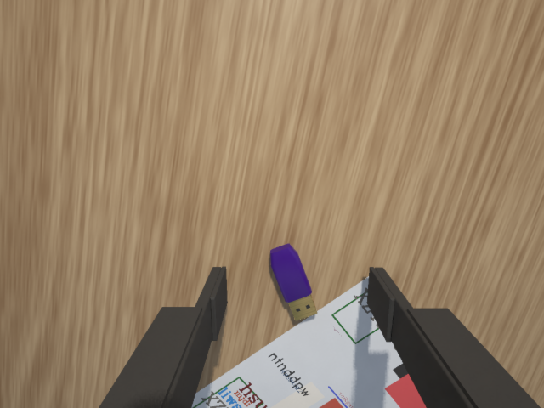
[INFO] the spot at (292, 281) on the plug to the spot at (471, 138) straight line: 0.107 m.
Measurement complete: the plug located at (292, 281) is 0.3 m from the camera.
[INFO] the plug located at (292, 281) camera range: 0.3 m.
